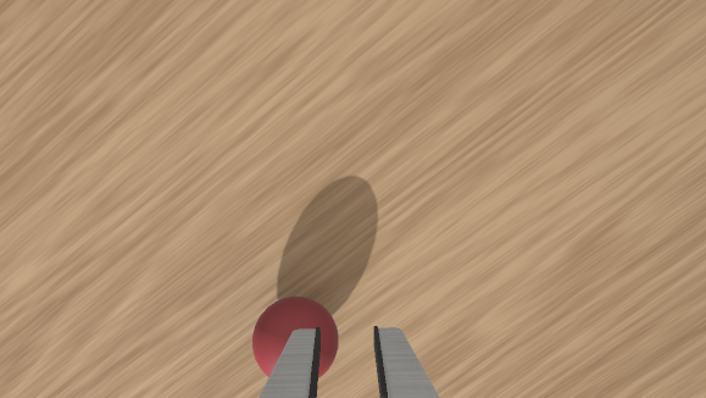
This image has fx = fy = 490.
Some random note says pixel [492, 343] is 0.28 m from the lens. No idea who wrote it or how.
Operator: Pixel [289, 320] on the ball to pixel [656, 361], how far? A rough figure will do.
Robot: 0.19 m
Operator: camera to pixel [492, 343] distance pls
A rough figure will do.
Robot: 0.25 m
